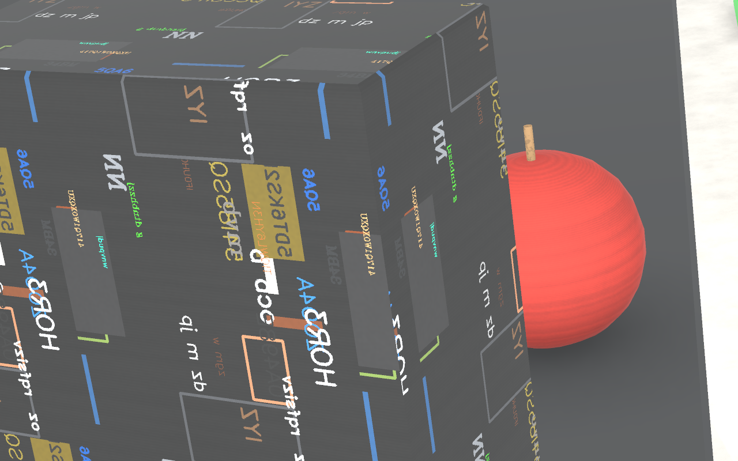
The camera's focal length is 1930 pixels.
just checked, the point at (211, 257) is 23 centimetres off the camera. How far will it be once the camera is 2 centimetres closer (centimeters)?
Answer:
21 centimetres.
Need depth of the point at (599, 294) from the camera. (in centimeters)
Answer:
About 44 centimetres.
